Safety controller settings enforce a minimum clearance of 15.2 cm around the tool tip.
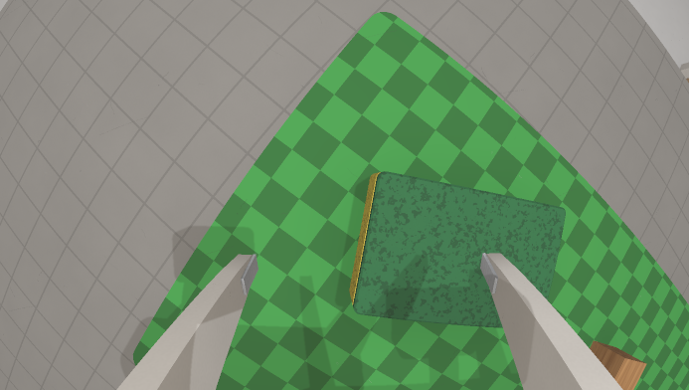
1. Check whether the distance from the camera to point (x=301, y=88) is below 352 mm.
Yes.
